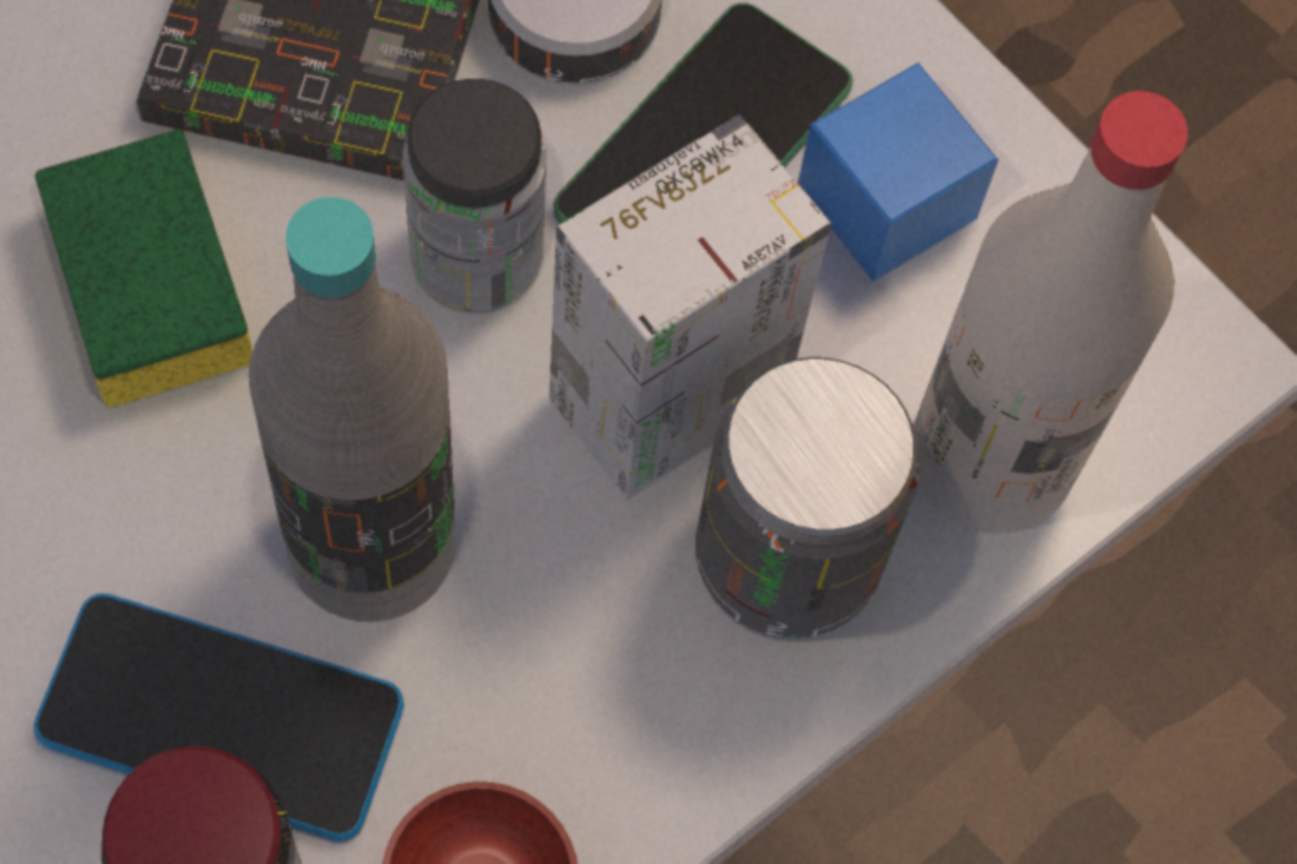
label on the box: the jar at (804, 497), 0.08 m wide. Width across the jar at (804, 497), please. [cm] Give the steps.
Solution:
Physical size: about 8.0 cm (given)
No estimate is needed, so the answer is 8.0 cm.
